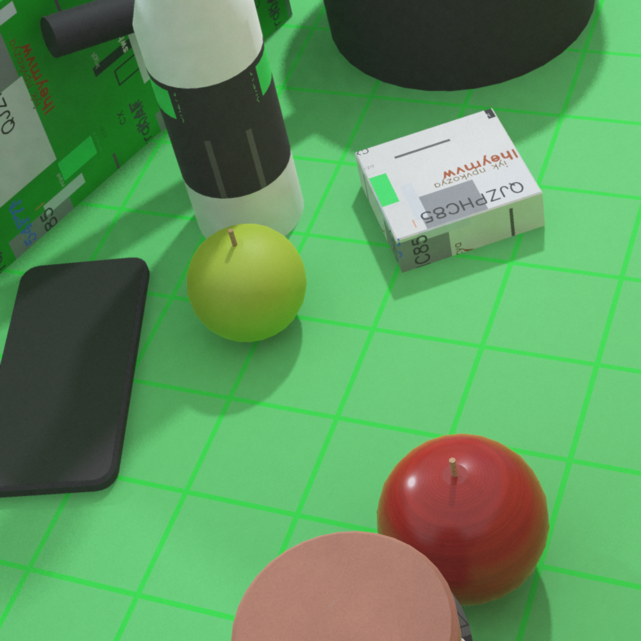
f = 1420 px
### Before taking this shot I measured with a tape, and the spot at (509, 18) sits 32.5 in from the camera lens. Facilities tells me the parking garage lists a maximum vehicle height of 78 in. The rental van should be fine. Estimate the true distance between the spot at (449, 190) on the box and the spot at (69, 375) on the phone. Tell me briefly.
It comes to 8.9 in.

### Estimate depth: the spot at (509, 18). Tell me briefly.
The answer is 32.5 in.

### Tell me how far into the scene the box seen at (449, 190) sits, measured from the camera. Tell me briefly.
It's 30.3 in away.

